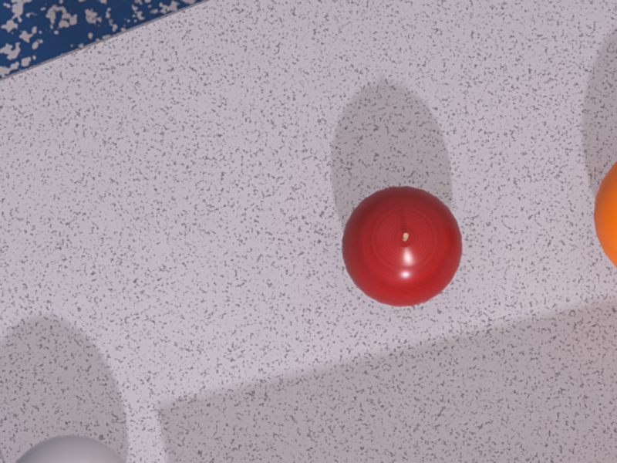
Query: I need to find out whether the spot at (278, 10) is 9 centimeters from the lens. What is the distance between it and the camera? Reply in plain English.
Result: The camera is 93.6 centimeters from the spot at (278, 10).
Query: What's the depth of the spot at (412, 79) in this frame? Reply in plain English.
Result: Maybe 93 centimeters.
